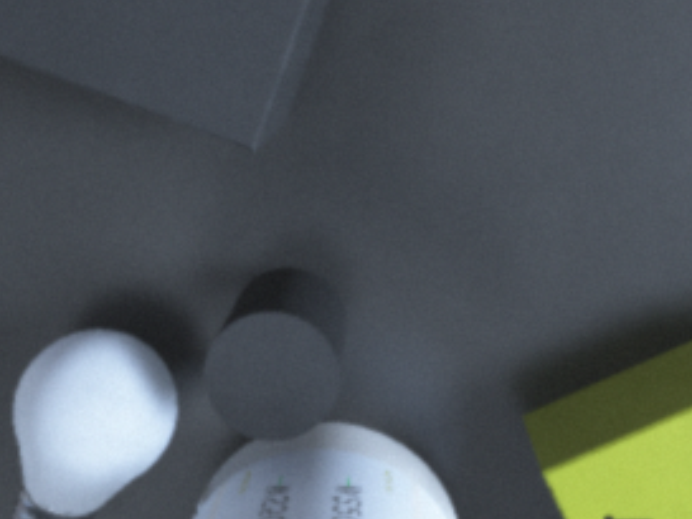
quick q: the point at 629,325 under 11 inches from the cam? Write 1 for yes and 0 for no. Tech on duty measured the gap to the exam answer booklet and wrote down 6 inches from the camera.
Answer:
1.
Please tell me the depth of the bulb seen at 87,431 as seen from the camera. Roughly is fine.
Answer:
Roughly 8 inches.
